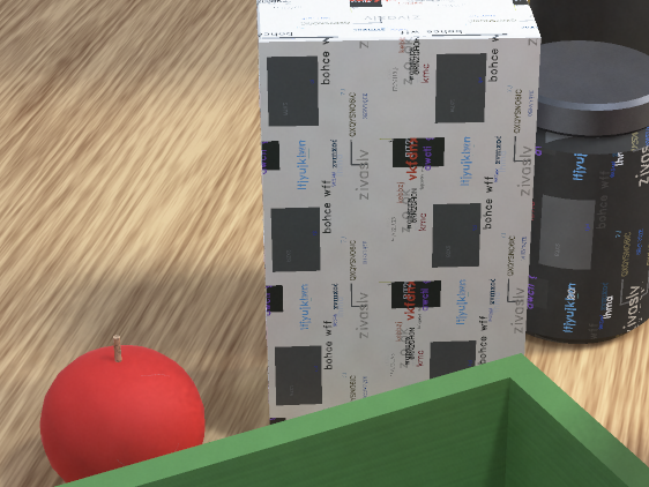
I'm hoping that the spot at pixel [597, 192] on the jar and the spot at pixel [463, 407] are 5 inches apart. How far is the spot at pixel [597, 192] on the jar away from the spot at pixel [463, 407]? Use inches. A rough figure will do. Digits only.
6

